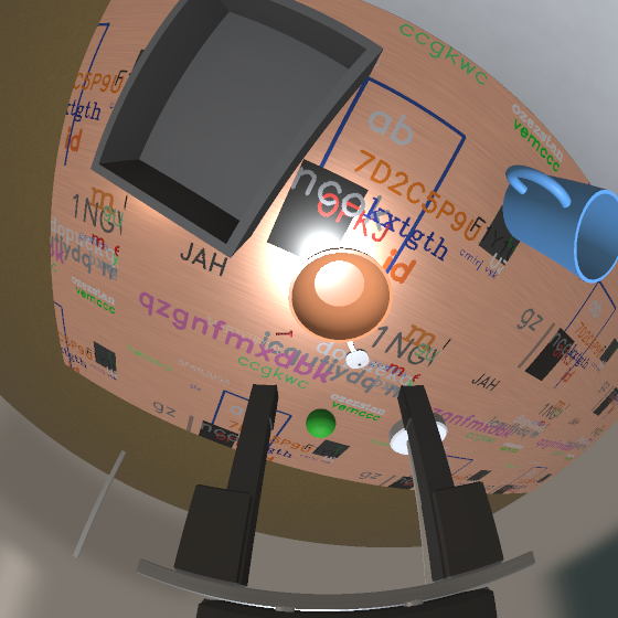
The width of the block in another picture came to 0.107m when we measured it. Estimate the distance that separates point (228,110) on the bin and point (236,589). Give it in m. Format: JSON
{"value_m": 0.293}
